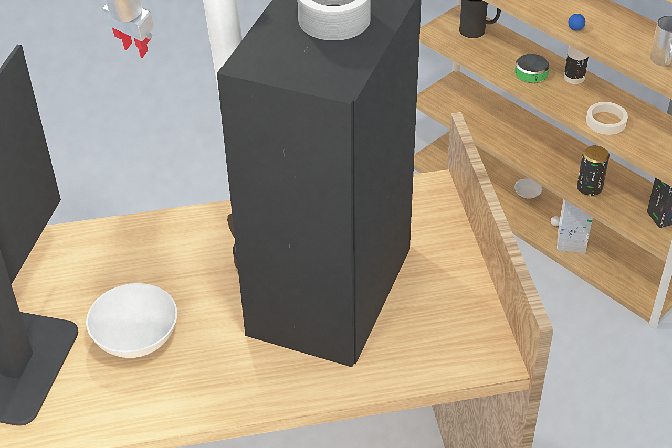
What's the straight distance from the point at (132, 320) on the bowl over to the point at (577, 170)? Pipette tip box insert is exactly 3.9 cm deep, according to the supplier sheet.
146 cm
